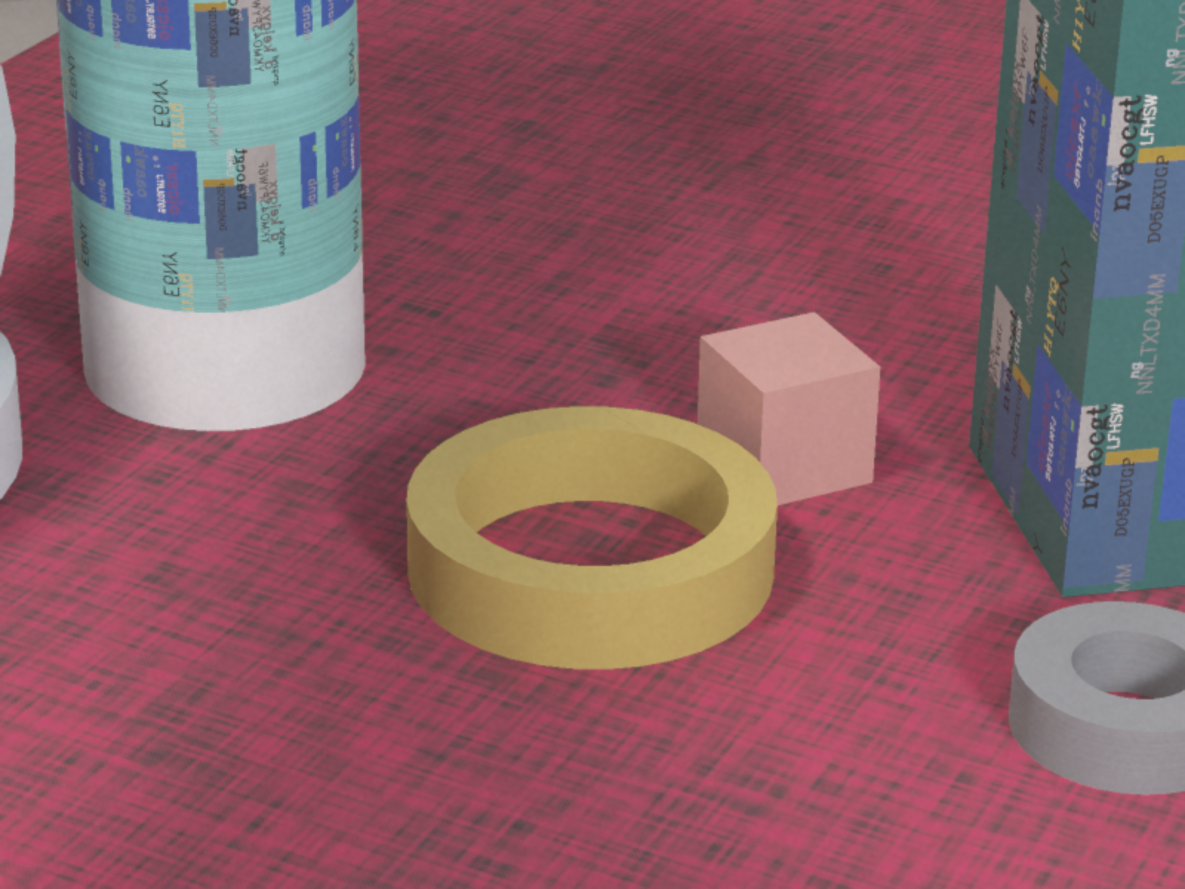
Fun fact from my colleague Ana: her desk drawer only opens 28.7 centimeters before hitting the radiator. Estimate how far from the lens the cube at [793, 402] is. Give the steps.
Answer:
Physical size ≈ 5.4 cm
Edges: (705, 428), (877, 391)
Size in the image = √((877 - 705)² + (428 - 391)²) = 176 px
Focal length ≈ 3120 px
Distance from the camera = focal length · physical size / size in the image = 3120 · 5.4 / 176 = 95.7 cm
